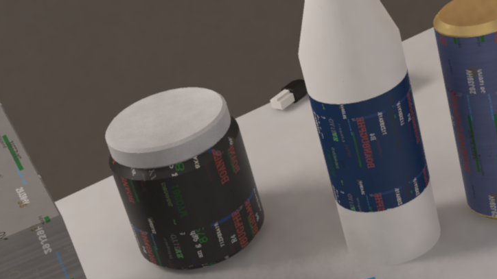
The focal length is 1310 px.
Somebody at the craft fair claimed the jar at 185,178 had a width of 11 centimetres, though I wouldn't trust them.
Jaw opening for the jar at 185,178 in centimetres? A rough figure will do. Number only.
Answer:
9
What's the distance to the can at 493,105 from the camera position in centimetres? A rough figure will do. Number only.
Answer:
77
